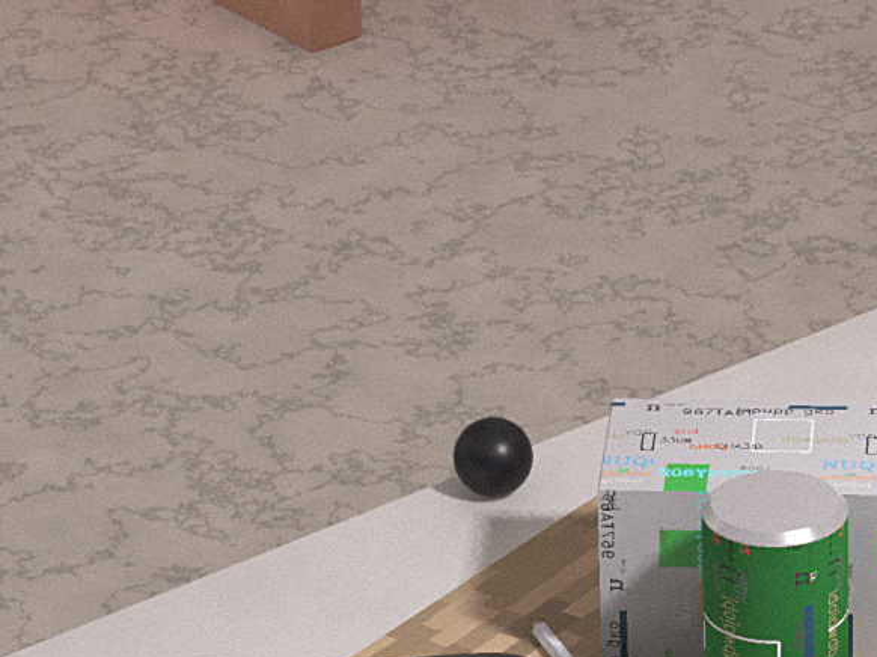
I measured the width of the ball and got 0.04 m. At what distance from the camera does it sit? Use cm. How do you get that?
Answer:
Real size ≈ 4.0 cm, as given
Edges: (454, 457), (532, 457)
Size in the image = 532 - 454 = 78 px
Focal length ≈ 5230 px
Depth = focal length × real size / size in the image = 5230 × 4.0 / 78 = 268.2 cm
